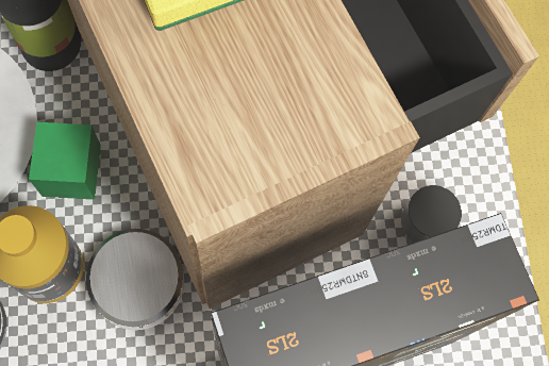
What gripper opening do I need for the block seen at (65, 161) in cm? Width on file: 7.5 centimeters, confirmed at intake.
7.5

